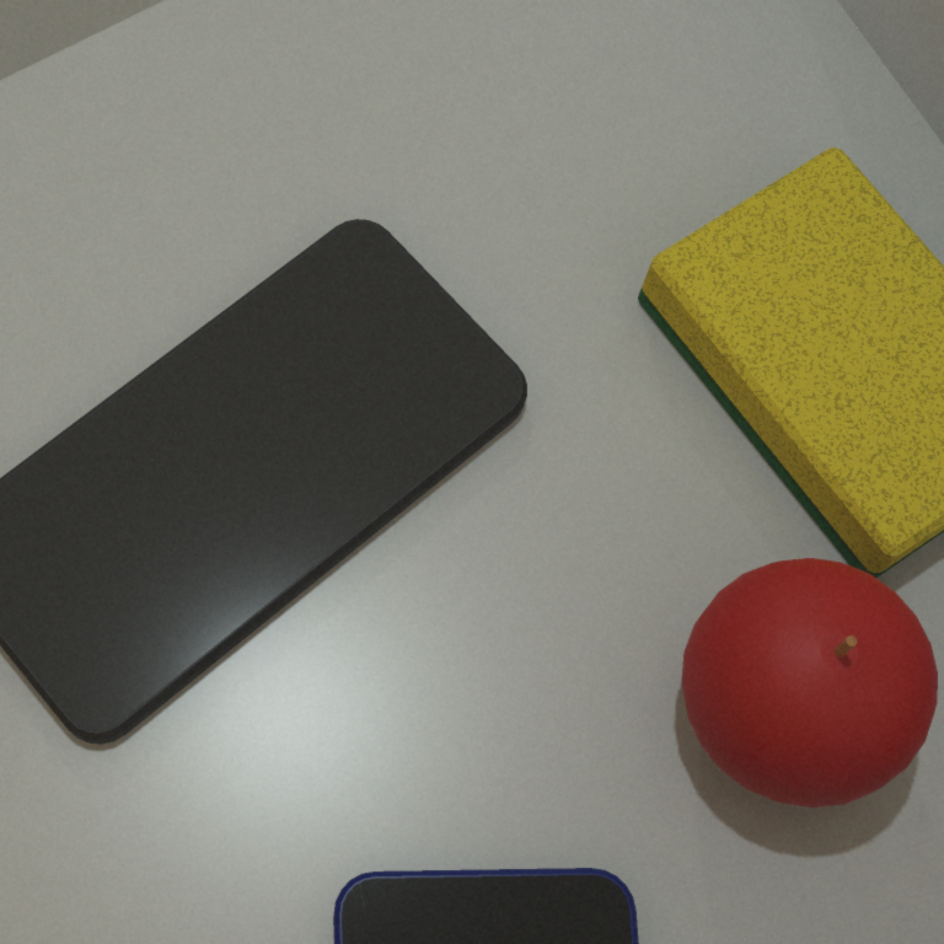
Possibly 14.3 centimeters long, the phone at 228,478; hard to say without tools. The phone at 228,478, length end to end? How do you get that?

Distance from the camera ≈ 48.9 cm
Edges: (5, 651), (448, 293)
Apparent size = √((448 - 5)² + (651 - 293)²) = 570 px
Focal length ≈ 1790 px
Physical size = distance from the camera × apparent size / focal length = 48.9 × 570 / 1790 = 15.6 cm
